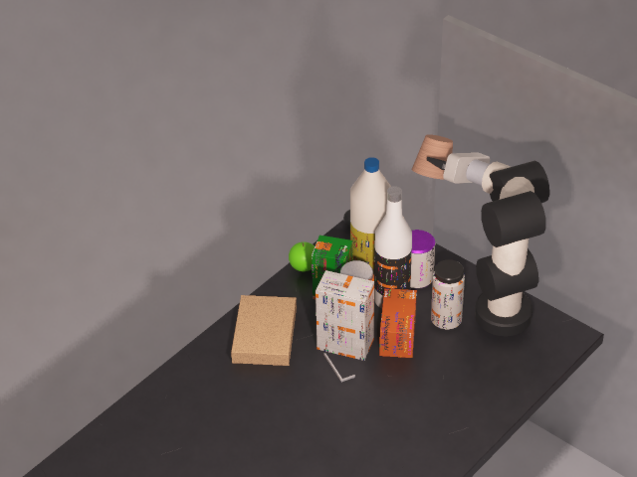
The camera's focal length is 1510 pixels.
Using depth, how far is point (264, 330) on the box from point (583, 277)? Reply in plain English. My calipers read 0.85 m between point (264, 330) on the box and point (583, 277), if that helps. It comes to 0.85 m.
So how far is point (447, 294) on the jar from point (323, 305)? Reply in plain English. I get 0.26 m.
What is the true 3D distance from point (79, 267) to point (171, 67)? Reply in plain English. 1.01 m
